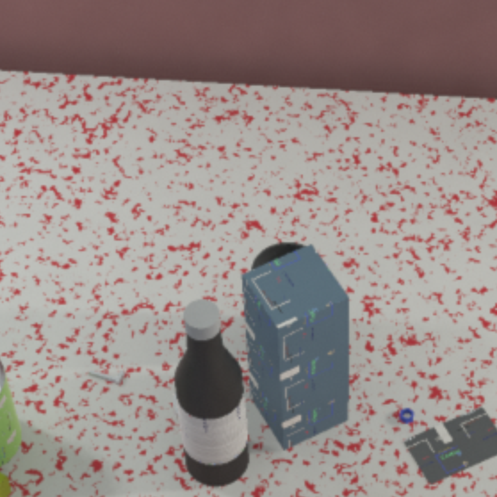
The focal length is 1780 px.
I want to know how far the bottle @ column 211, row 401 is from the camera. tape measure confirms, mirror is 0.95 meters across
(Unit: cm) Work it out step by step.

True span ≈ 5.7 cm
Edges: (177, 395), (243, 390)
Span in the image = sqrt((243 - 177)^2 + (395 - 390)^2) = 66 px
Depth = focal length * true span / span in the image = 1780 * 5.7 / 66 = 153.7 cm
